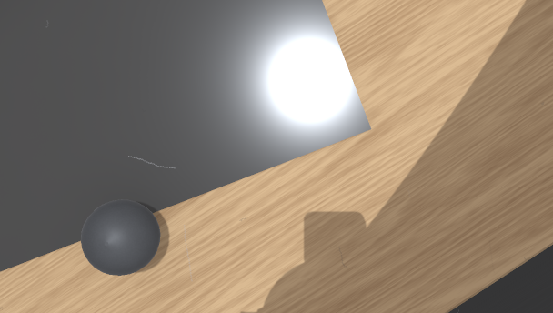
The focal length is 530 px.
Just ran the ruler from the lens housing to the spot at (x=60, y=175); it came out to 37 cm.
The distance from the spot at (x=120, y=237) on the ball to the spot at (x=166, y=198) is 5 cm.
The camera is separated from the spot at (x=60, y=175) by 37 cm.
